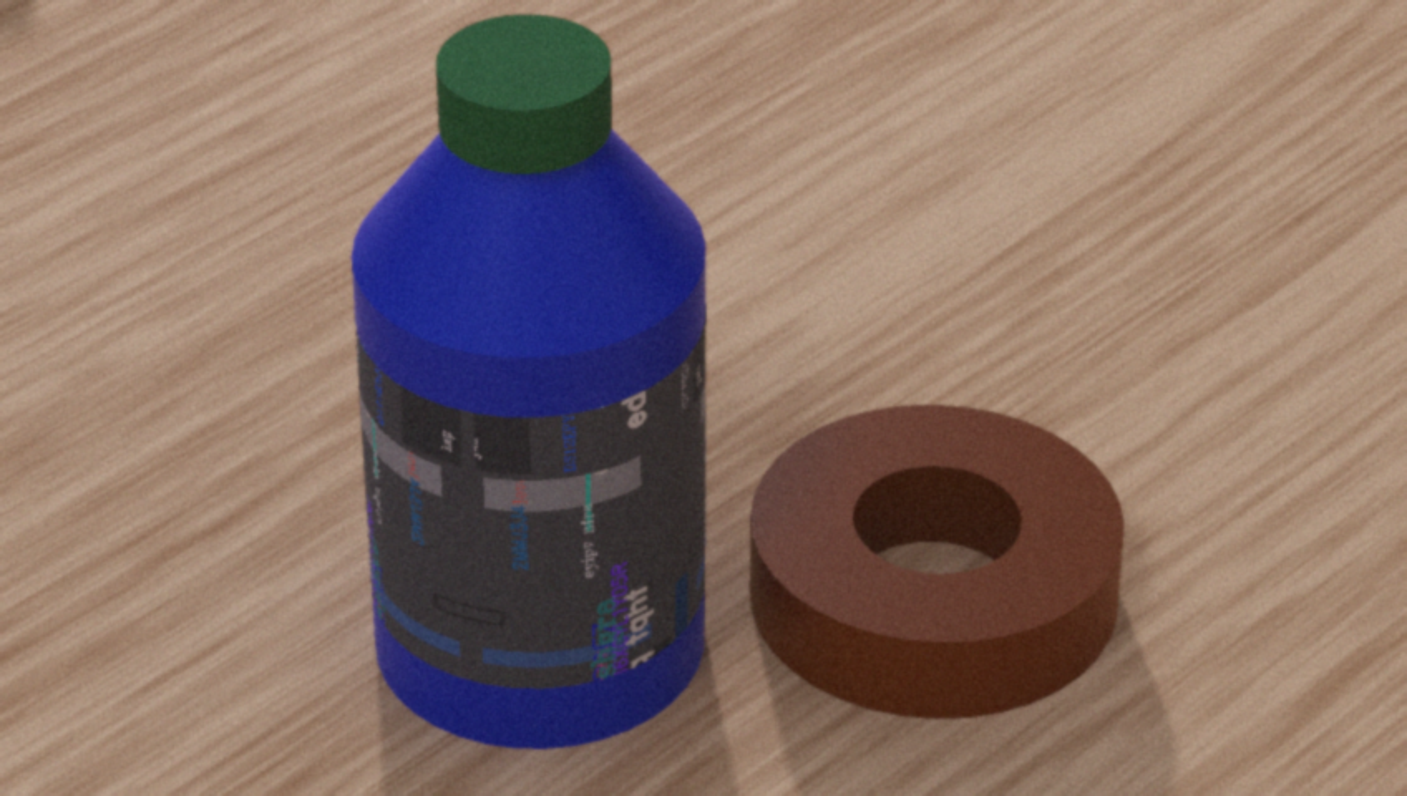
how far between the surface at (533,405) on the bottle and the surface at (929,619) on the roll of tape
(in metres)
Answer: 0.095
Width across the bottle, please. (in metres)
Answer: 0.061
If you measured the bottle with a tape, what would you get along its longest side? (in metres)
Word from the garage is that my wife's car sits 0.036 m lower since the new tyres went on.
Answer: 0.138
